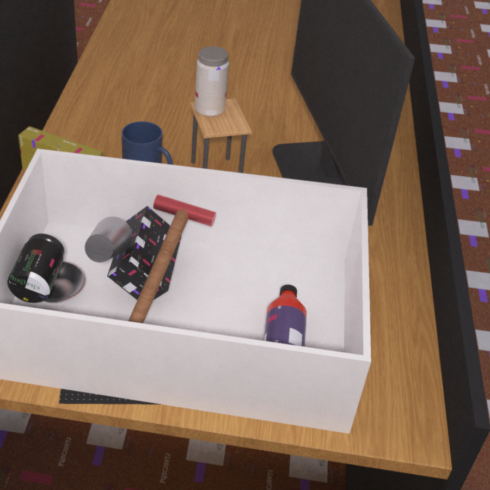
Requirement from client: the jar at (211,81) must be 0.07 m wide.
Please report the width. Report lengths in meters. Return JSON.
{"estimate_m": 0.06}
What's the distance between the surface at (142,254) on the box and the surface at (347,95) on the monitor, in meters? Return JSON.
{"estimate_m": 0.5}
